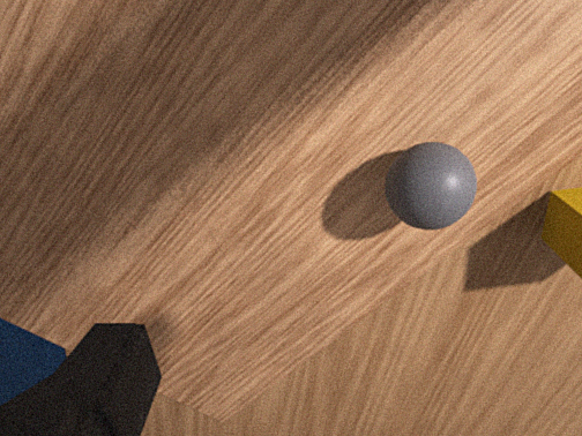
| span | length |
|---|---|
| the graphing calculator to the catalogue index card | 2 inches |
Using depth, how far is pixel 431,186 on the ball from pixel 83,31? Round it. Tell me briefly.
Straight-line distance, pixel 431,186 on the ball to pixel 83,31: 7 inches.
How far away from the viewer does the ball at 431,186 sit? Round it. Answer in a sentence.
The z-distance from the camera to the ball at 431,186 is 7 inches.
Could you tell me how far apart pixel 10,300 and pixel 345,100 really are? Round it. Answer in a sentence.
The direct distance between pixel 10,300 and pixel 345,100 works out to 10 inches.
